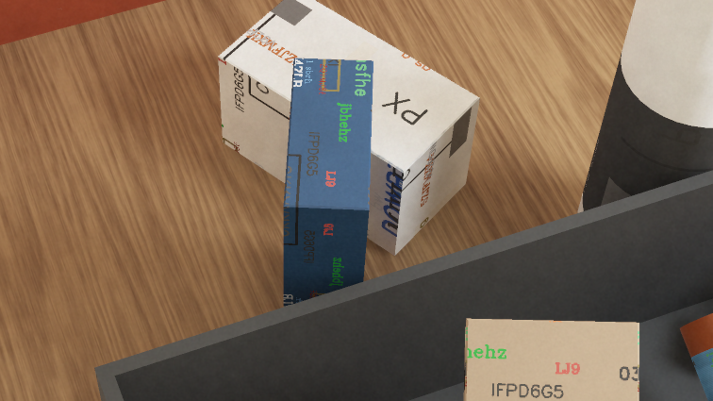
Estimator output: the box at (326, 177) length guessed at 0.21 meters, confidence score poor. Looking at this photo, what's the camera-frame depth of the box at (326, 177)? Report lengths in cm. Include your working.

Actual size ~ 11.0 cm
Opposite edges: (323, 294), (330, 60)
Size in the image = sqrt((330 - 323)**2 + (294 - 60)**2) = 234 px
Focal length ~ 1470 px
Depth = focal length * actual size / size in the image = 1470 * 11.0 / 234 = 69.1 cm
